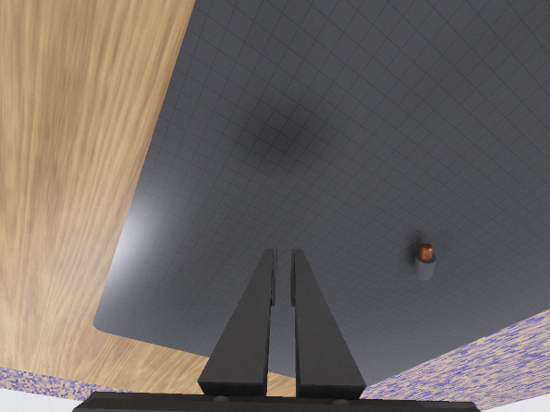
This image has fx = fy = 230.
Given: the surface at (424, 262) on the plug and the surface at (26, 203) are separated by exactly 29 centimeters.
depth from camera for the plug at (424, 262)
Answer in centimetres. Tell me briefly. That's 17.6 centimetres.
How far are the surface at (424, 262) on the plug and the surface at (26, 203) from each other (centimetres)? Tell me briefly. Based on your figure, 29 centimetres.
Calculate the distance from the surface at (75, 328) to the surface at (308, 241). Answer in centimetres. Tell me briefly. It comes to 28.6 centimetres.
